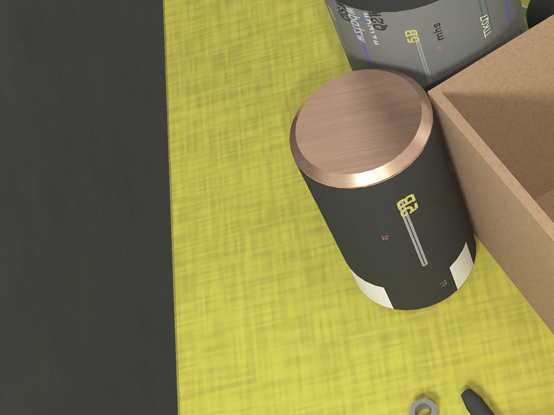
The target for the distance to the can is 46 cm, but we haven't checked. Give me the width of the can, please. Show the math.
Depth ≈ 55.3 cm
Endpoints: (325, 221), (449, 159)
Size in pixels = √((449 - 325)² + (221 - 159)²) = 139 px
Focal length ≈ 1190 px
Actual size = depth · size in pixels / focal length = 55.3 · 139 / 1190 = 6.5 cm
